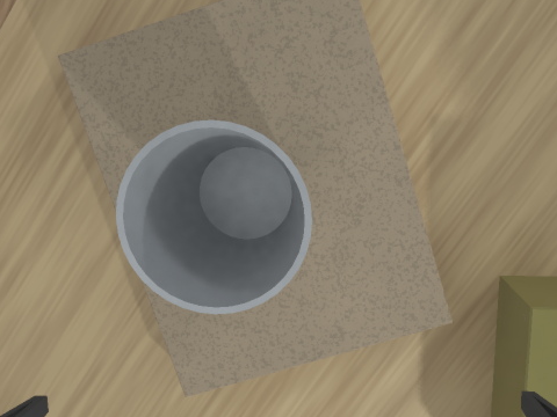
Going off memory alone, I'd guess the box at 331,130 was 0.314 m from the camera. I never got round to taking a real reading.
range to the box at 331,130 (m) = 0.324
